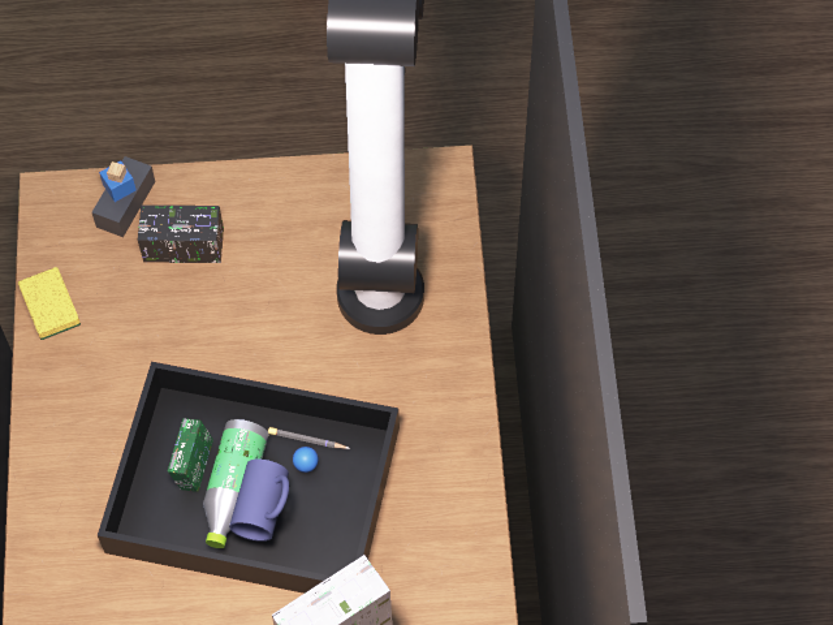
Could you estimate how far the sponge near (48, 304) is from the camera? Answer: 10.2 feet
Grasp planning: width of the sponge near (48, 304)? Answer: 0.2 feet
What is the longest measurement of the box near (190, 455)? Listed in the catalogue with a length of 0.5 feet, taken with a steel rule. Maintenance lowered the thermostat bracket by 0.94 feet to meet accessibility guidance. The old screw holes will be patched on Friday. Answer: 0.5 feet
